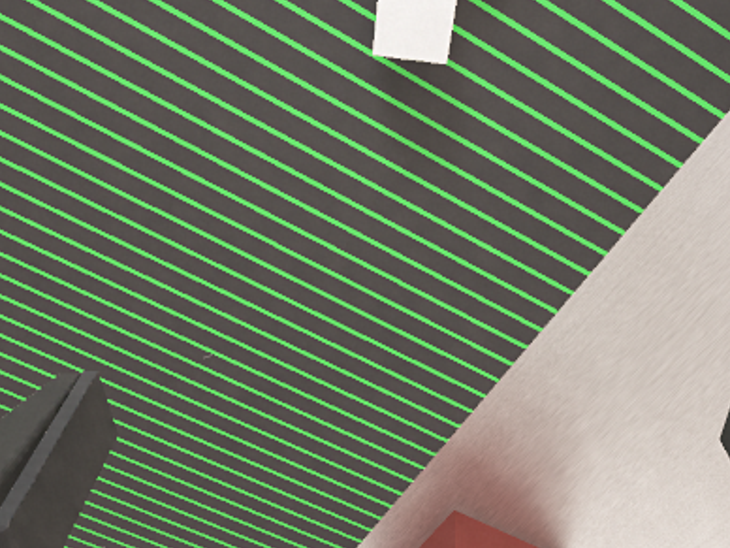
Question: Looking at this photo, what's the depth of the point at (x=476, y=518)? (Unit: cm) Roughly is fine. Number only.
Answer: 192

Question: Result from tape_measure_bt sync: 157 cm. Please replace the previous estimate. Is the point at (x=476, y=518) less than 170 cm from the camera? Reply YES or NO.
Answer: YES.

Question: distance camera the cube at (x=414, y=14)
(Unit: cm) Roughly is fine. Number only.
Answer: 29

